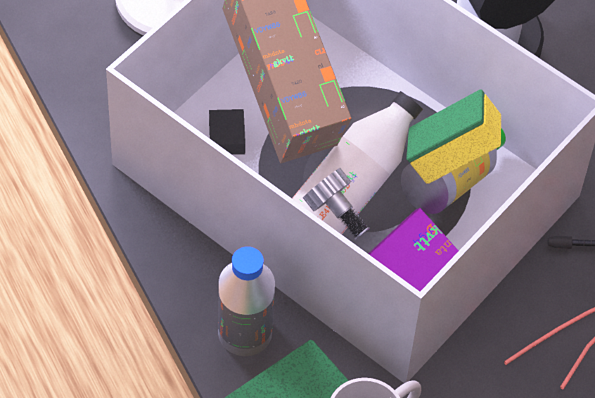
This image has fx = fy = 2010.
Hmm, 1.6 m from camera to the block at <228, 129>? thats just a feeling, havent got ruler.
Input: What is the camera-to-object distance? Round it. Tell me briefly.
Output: About 2.2 m.
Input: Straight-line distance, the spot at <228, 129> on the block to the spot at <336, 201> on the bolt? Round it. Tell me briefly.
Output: The distance is about 0.2 m.
